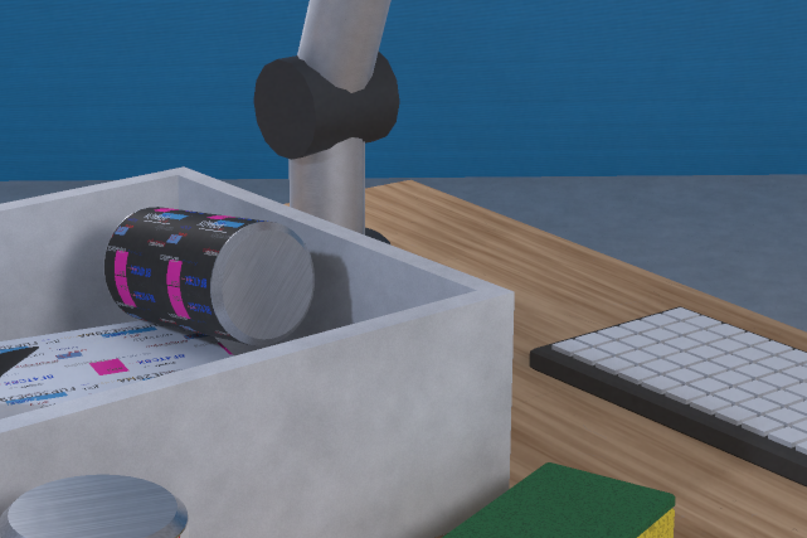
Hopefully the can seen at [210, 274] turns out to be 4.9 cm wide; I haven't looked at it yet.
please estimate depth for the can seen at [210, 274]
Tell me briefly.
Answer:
The camera sees the can seen at [210, 274] at a depth of 99.3 cm.
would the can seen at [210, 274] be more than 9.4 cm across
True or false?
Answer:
false
